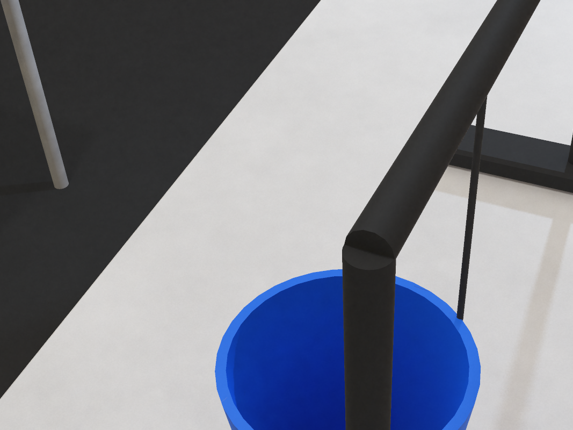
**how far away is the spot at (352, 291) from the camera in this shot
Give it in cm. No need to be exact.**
15

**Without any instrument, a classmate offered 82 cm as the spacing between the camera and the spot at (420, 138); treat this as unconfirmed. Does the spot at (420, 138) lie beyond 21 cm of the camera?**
no

